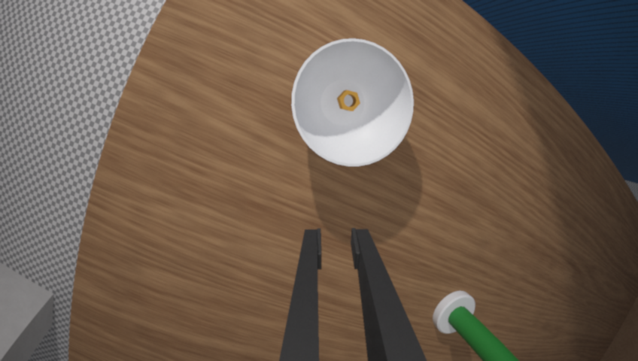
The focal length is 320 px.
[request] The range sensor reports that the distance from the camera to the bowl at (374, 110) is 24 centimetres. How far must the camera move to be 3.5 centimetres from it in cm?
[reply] 20.5
